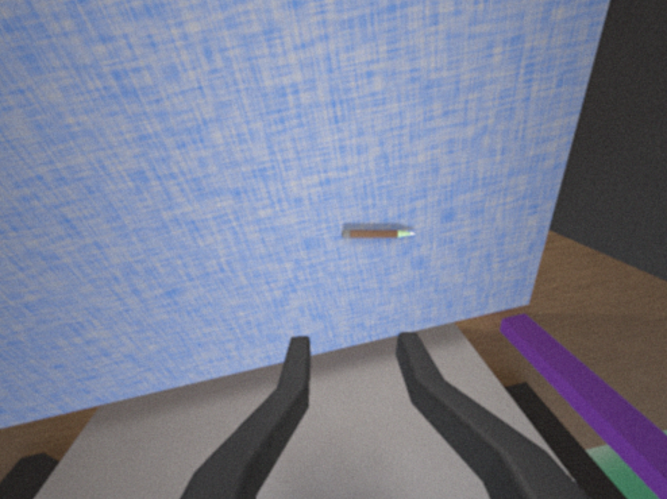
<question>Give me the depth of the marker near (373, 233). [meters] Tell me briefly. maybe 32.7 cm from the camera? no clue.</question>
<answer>Around 0.314 meters.</answer>
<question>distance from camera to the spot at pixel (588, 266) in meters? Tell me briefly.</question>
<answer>1.655 meters or so.</answer>
